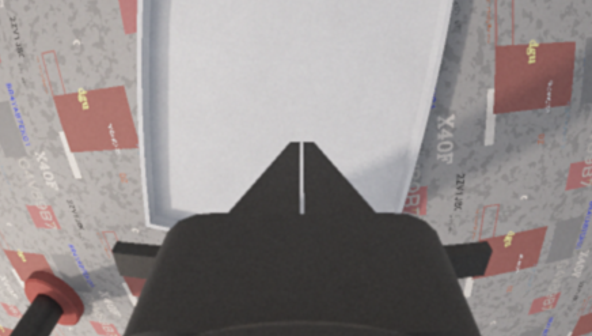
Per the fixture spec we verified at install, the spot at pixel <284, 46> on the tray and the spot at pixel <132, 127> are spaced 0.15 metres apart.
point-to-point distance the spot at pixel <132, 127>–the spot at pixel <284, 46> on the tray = 0.15 metres.
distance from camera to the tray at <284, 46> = 0.277 metres.
